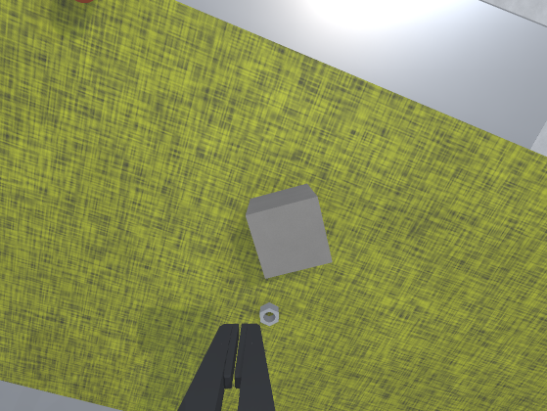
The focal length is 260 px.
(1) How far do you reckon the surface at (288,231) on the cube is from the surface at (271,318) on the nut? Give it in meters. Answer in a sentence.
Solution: I get 0.106m.
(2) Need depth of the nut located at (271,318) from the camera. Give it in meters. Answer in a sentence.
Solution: I'd estimate 0.23m.
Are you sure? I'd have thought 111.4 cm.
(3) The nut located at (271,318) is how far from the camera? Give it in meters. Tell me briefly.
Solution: 0.23m from the camera.
